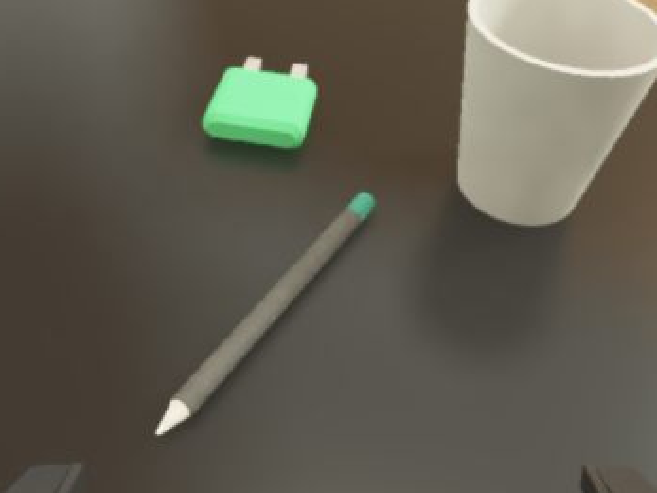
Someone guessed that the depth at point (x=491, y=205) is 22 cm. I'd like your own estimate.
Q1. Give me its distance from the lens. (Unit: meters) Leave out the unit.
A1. 0.29

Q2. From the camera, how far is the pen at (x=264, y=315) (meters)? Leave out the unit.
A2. 0.241

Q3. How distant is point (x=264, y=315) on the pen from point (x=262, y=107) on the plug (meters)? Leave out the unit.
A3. 0.109

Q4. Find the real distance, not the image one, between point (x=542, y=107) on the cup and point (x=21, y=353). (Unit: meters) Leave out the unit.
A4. 0.186

